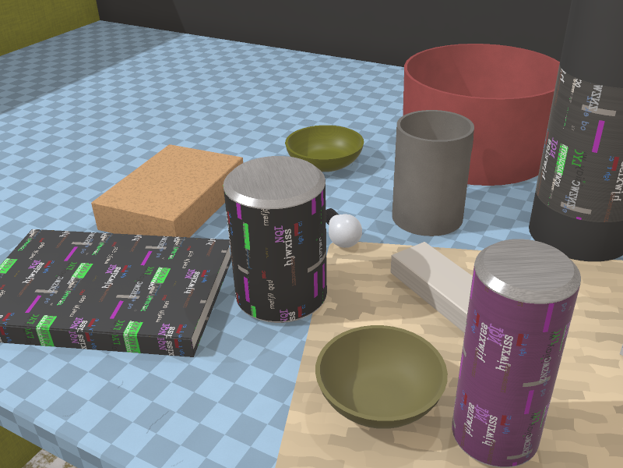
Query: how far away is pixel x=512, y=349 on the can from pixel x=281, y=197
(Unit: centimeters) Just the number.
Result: 18.6
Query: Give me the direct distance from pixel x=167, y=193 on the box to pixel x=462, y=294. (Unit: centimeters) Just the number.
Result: 28.9
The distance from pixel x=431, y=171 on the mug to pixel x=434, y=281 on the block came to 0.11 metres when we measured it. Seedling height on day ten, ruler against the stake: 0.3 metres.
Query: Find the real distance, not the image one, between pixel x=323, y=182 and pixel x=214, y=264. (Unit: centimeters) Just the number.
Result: 13.7
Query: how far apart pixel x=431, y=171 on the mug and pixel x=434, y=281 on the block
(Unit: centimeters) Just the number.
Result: 11
